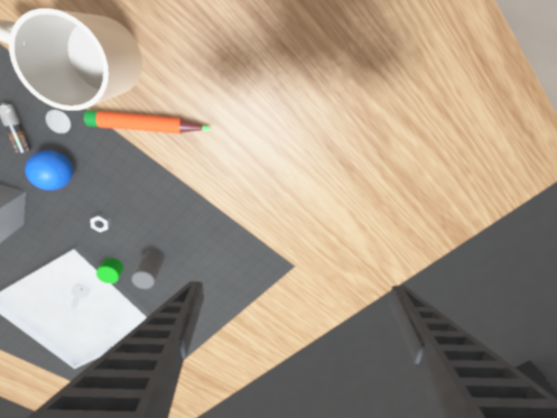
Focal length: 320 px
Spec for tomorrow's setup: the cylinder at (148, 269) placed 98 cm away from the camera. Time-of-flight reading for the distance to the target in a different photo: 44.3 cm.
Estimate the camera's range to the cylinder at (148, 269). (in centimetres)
38.9
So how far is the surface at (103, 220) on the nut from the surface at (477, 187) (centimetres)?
46.4
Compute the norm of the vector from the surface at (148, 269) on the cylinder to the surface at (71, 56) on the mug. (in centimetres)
24.3
